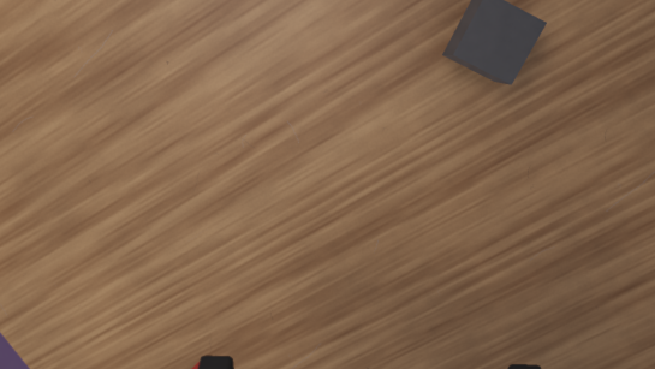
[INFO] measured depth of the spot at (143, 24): 9 inches.
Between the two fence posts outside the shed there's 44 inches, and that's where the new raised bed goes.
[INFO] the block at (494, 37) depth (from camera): 7 inches.
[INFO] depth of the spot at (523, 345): 10 inches.
